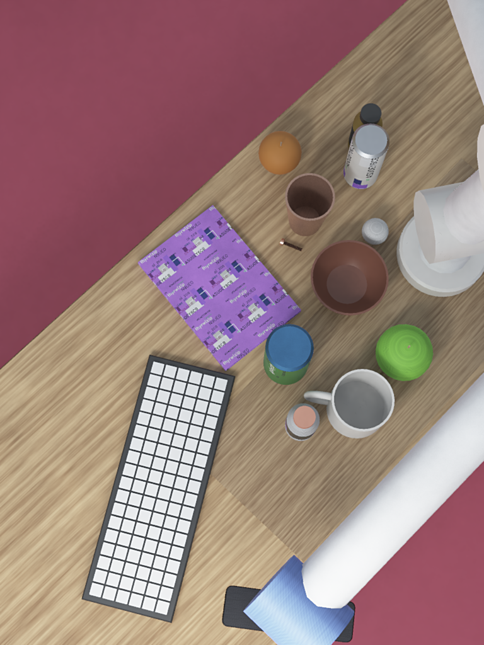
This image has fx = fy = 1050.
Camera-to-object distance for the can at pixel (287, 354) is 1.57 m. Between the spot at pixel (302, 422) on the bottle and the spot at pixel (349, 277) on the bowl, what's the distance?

0.28 m

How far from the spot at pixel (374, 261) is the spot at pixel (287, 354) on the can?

0.25 m

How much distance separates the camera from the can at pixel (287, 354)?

1.57 m

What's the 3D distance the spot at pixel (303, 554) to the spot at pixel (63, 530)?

0.38 m

